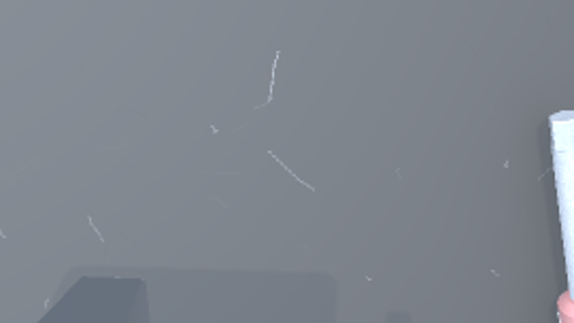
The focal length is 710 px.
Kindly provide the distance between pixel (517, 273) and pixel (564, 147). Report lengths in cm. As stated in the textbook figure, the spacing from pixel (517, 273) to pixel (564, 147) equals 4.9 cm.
4.9 cm

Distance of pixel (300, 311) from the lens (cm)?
21.3 cm

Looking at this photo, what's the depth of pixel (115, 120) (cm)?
17.7 cm

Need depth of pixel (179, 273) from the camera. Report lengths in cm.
19.5 cm

